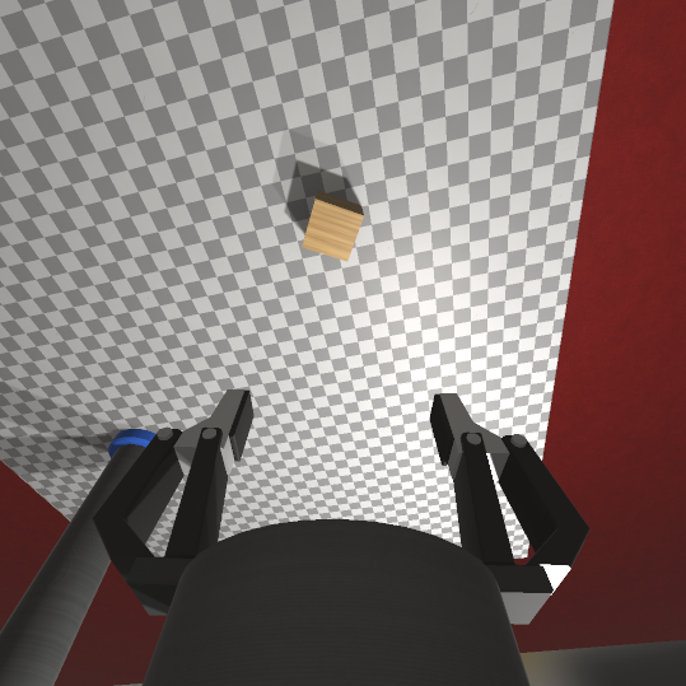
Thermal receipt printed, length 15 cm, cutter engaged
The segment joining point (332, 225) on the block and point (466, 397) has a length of 32.9 cm.
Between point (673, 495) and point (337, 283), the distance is 263.2 cm.
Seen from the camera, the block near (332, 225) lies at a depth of 34.1 cm.
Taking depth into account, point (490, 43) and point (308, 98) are 16.1 cm apart.
